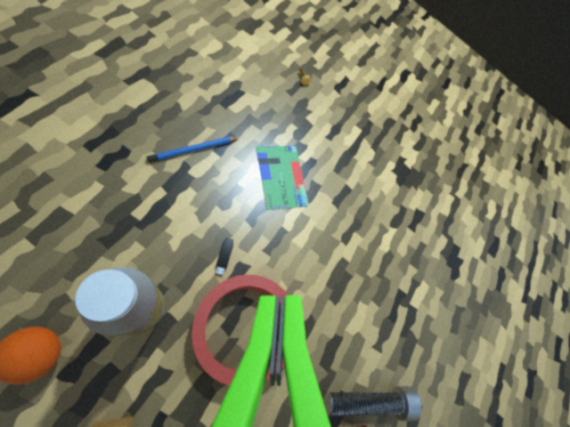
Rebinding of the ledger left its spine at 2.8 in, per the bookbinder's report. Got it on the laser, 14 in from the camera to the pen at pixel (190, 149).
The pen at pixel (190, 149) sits 14 in from the camera.
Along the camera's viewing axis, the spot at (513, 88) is 23.4 in out.
